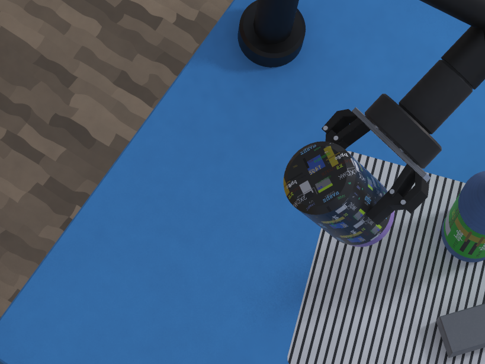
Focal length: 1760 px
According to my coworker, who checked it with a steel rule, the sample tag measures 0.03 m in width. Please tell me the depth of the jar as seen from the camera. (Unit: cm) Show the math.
True span: about 6.6 cm
Edge pixels: (316, 224), (362, 165)
Span in pixels = sqrt((362 - 316)^2 + (224 - 165)^2) = 75 px
Depth = focal length * true span / span in pixels = 1760 * 6.6 / 75 = 154.9 cm
